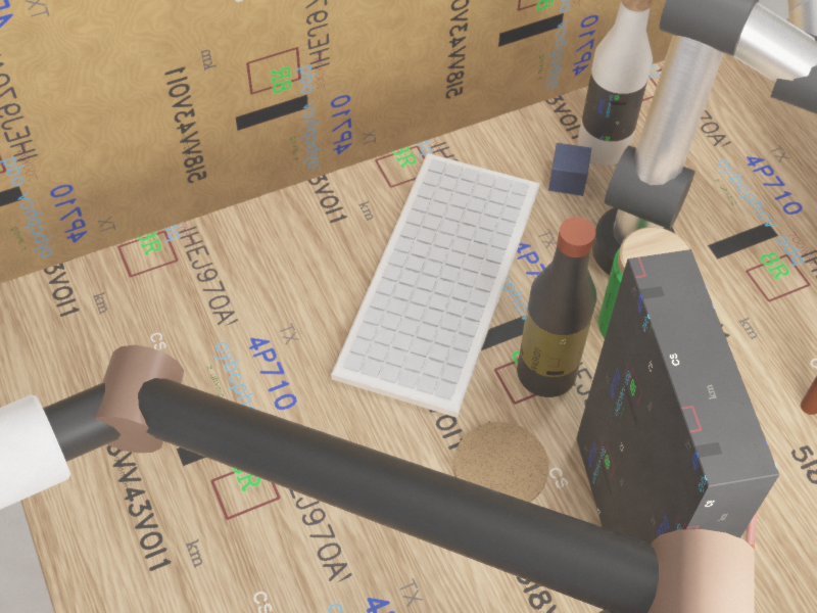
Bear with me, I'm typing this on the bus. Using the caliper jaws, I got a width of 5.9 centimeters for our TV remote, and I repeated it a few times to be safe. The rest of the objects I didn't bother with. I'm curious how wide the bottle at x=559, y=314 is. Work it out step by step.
Distance ~ 107.4 cm
Opposite edges: (528, 300), (592, 313)
Apparent size = sqrt((592 - 528)**2 + (313 - 300)**2) = 65 px
Focal length ~ 1200 px
True size = distance * apparent size / focal length = 107.4 * 65 / 1200 = 5.8 cm
